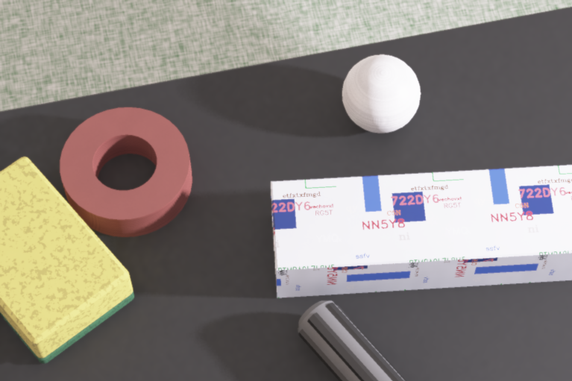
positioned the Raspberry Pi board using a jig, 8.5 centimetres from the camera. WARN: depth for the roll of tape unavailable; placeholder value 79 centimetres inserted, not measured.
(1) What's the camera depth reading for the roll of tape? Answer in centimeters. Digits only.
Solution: 75
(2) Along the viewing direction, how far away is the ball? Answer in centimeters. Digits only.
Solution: 74.2
